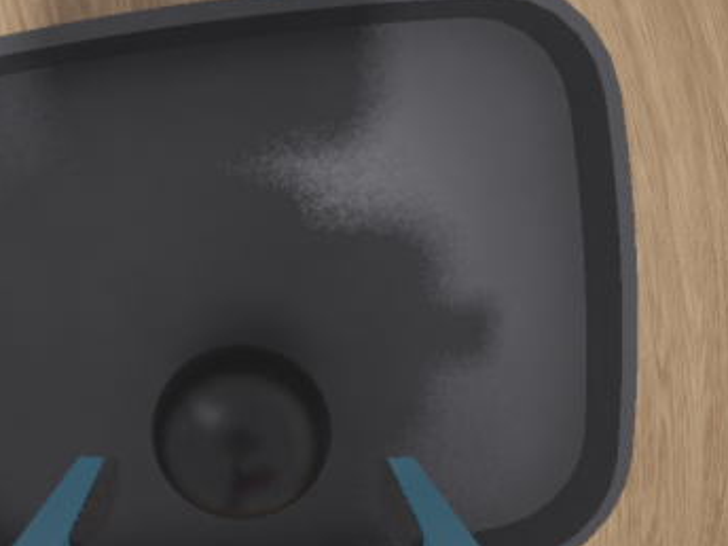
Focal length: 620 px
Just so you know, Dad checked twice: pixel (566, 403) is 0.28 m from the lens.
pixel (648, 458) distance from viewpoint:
0.299 m
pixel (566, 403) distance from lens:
0.28 m
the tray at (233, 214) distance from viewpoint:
0.245 m
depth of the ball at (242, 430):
0.192 m
